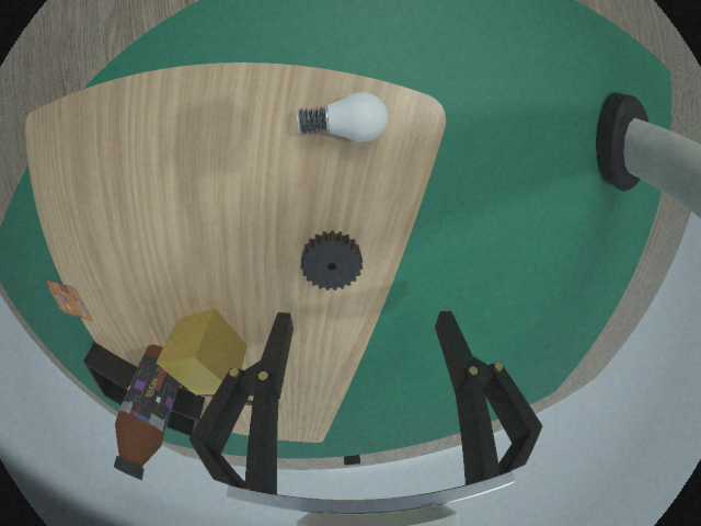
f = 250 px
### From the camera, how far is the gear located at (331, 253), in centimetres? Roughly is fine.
14cm

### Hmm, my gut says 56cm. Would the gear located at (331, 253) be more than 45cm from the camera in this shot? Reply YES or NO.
NO

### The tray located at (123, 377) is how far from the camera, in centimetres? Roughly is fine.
21cm

